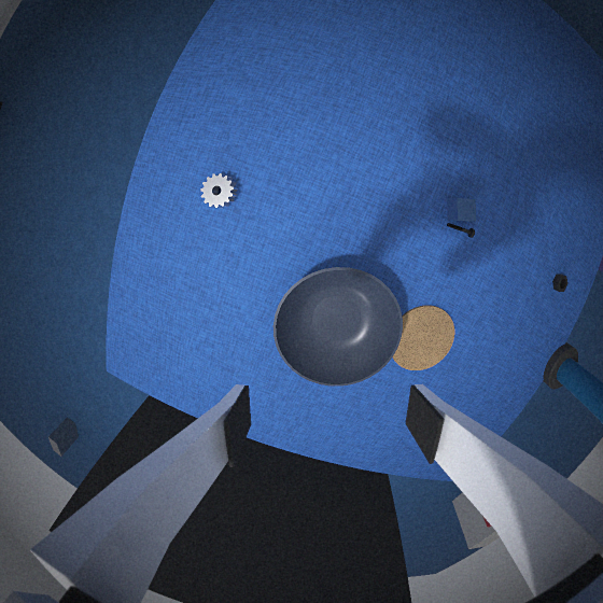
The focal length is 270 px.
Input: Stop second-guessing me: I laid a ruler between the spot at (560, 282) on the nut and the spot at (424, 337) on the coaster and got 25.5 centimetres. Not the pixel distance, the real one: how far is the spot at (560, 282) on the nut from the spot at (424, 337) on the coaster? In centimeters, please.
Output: 25.5
